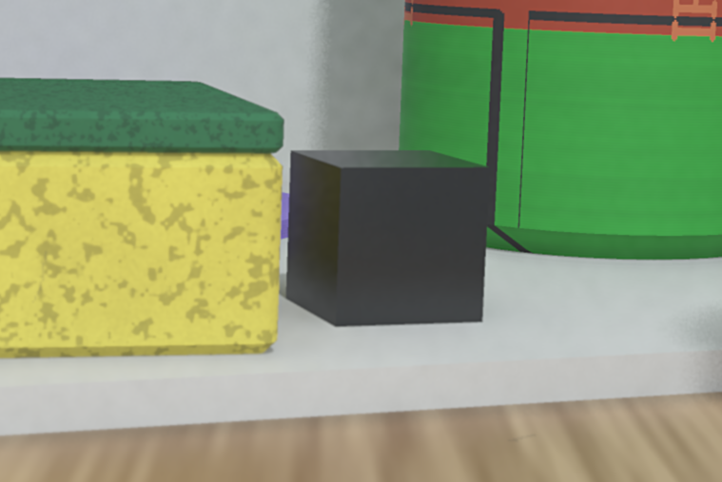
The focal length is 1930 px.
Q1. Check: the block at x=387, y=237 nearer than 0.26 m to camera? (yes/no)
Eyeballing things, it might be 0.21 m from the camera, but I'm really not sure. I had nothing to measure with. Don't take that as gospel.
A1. No

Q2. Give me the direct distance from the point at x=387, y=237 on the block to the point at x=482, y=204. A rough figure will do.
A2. 0.02 m

